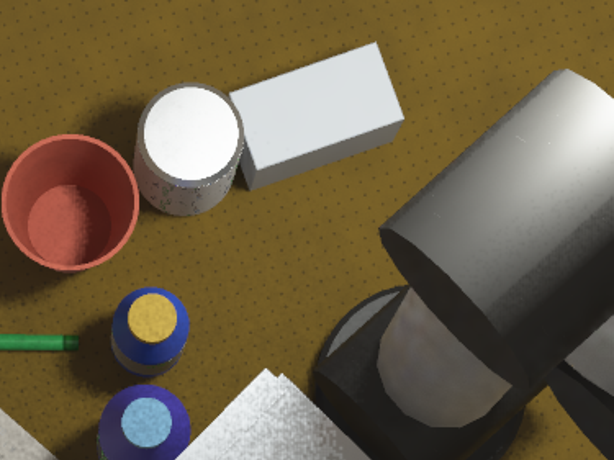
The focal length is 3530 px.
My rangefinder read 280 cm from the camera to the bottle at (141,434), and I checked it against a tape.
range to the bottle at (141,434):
280 cm
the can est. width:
9 cm
